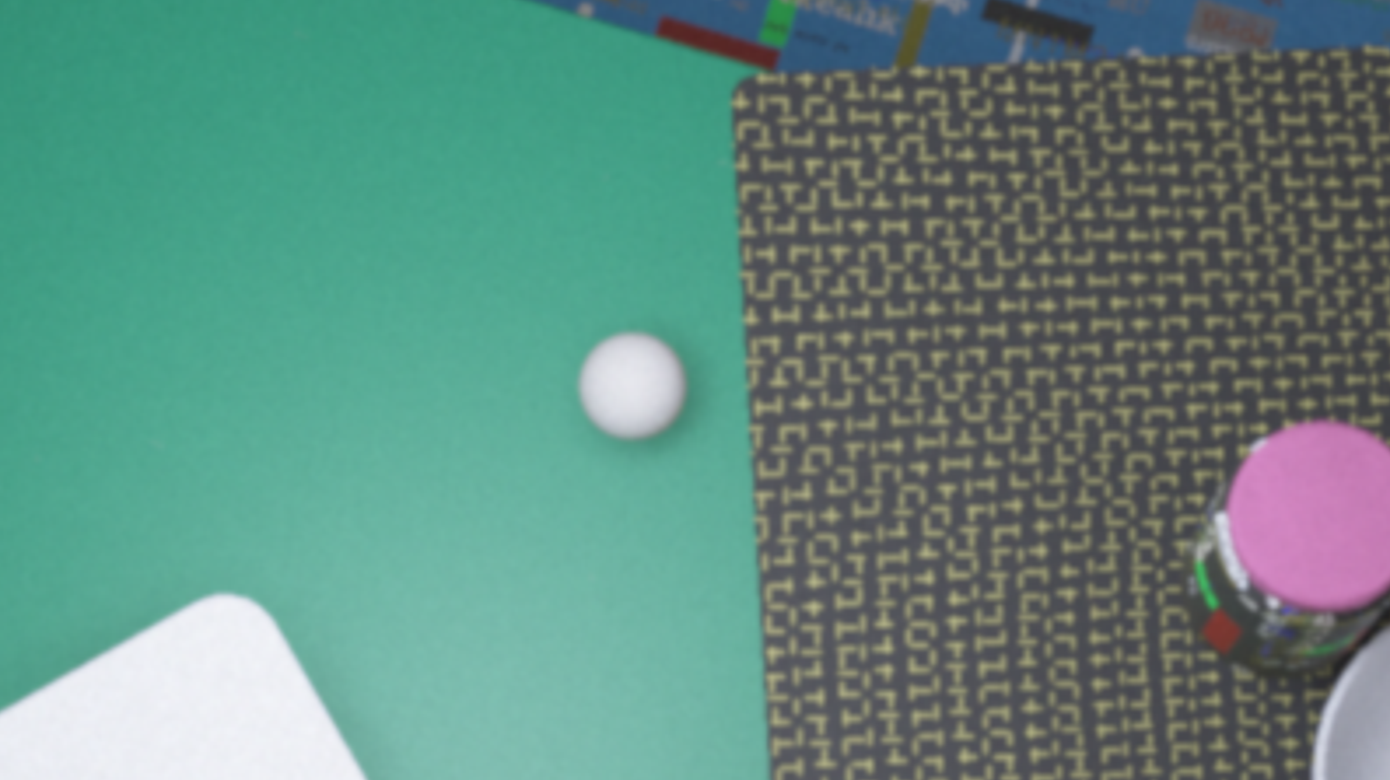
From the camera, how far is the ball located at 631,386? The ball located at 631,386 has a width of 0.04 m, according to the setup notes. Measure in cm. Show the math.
True size = 4.0 cm (given)
Endpoints: (582, 386), (684, 386)
Size in pixels = 684 − 582 = 102 px
Focal length ≈ 3990 px
Distance from the camera = focal length × true size / size in pixels = 3990 × 4.0 / 102 = 156.5 cm
